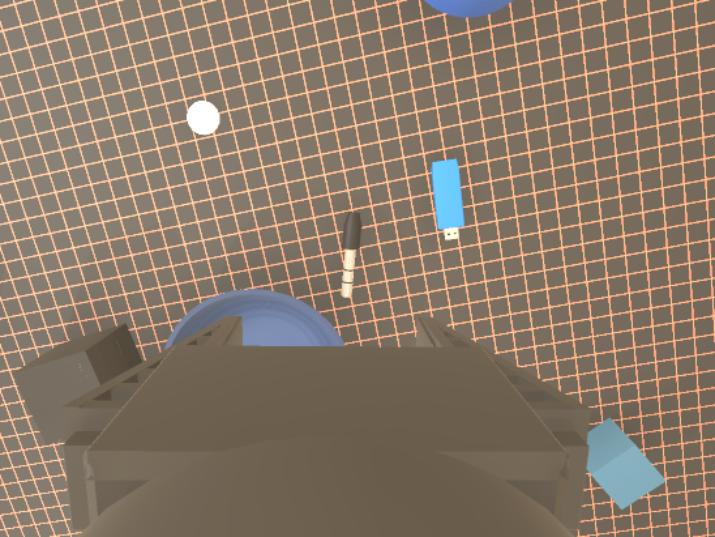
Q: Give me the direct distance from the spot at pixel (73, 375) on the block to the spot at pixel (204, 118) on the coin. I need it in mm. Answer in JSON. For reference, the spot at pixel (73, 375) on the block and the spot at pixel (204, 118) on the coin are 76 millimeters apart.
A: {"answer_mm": 76}
